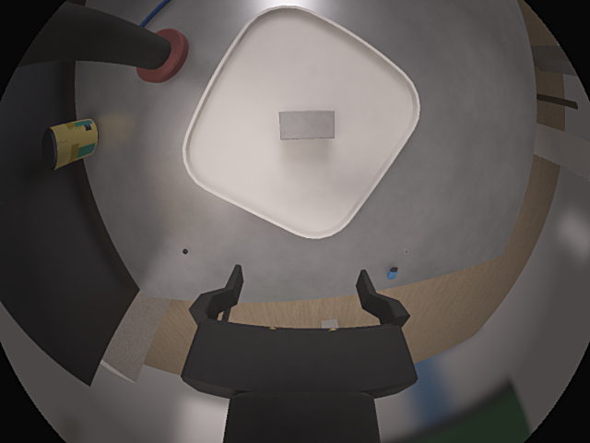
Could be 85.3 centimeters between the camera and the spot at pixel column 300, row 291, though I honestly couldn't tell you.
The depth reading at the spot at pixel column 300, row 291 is 39.9 centimeters.
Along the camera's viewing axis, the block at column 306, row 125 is 21.8 centimeters out.
